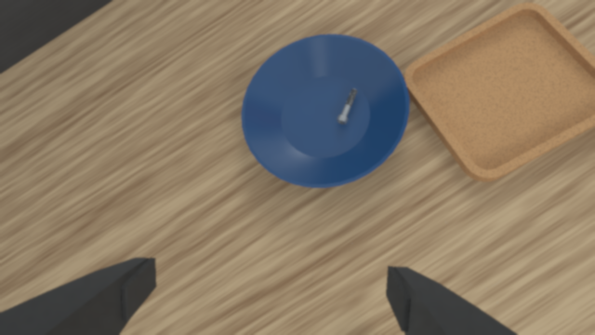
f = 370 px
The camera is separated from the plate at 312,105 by 13.3 inches.
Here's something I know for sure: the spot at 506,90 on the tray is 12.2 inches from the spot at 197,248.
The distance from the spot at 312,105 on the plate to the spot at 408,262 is 6.5 inches.
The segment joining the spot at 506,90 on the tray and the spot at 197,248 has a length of 12.2 inches.
